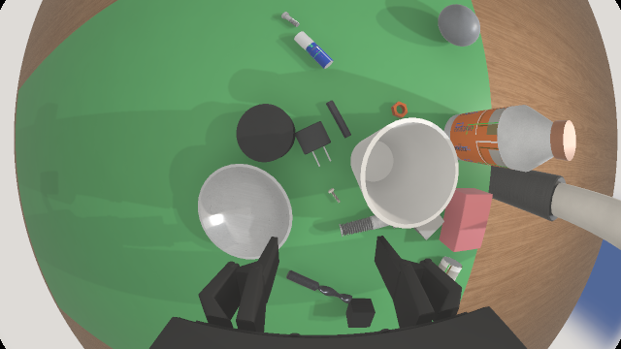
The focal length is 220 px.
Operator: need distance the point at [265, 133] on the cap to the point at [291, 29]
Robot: roughly 13.2 centimetres
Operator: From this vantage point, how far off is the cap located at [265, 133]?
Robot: I'd say 21.1 centimetres.
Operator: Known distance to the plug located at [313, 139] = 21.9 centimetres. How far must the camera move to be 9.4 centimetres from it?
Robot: It works out to 12.5 centimetres.
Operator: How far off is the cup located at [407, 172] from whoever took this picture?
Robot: 20.1 centimetres.
